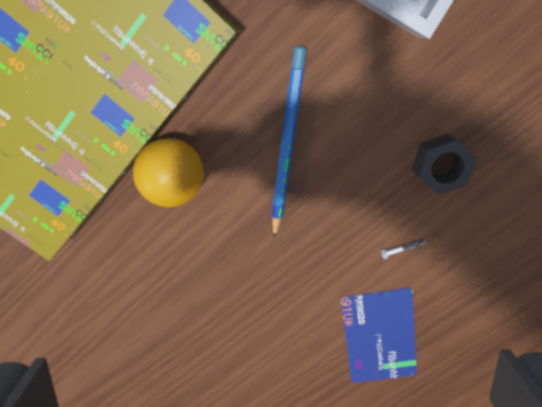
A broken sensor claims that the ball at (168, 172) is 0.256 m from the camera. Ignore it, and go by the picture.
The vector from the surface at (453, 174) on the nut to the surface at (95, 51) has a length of 0.228 m.
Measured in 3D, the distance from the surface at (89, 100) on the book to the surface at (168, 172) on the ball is 0.058 m.
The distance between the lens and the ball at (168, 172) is 0.25 m.
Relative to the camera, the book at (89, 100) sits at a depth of 0.24 m.
